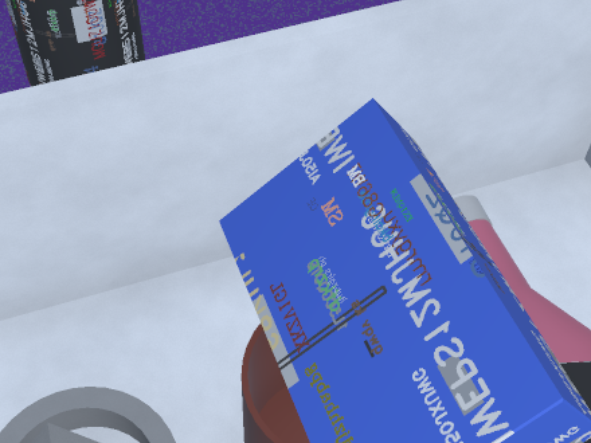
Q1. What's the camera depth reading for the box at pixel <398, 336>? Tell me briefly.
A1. Roughly 37.8 centimeters from the viewpoint.

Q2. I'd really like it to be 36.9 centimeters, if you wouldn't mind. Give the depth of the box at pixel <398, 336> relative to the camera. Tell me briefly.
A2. I'd say 37.8 centimeters.

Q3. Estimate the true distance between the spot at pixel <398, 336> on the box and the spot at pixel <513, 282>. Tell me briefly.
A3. About 16.2 centimeters apart.

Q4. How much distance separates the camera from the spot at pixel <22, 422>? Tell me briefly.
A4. About 50 centimeters.

